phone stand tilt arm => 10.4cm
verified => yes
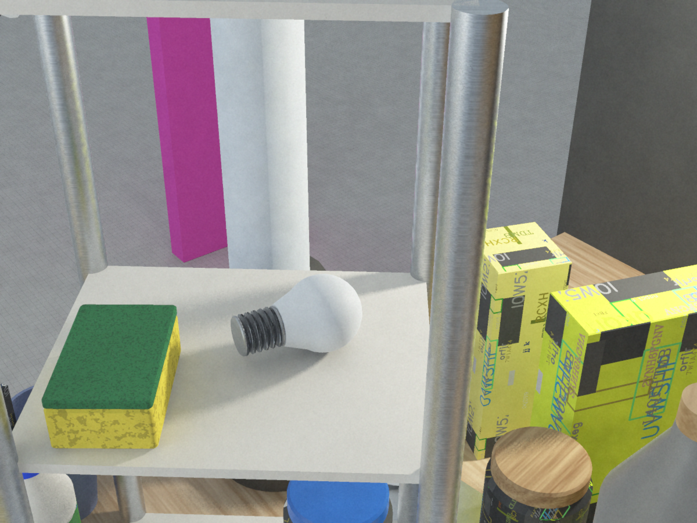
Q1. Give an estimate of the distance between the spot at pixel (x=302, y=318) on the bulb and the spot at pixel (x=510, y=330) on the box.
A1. Measured point to point, the spot at pixel (x=302, y=318) on the bulb and the spot at pixel (x=510, y=330) on the box are 29cm apart.

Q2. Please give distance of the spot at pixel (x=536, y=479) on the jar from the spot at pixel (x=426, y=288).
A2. The spot at pixel (x=536, y=479) on the jar and the spot at pixel (x=426, y=288) are 15.5cm apart.

